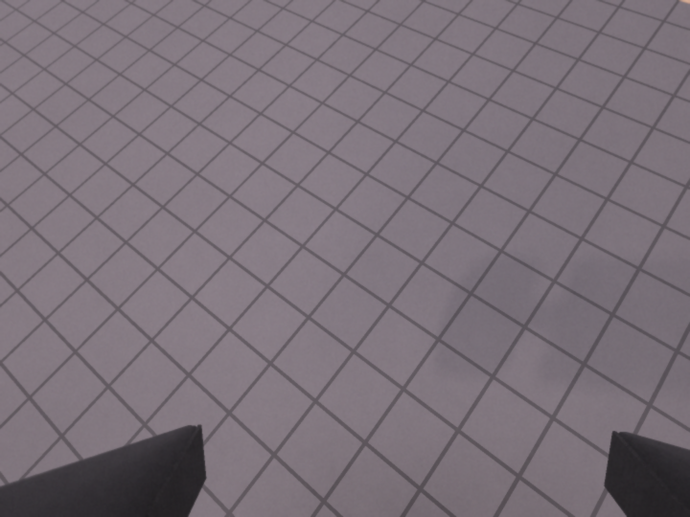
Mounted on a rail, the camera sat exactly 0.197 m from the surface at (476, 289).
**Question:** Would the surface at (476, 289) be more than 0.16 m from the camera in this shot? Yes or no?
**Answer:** yes

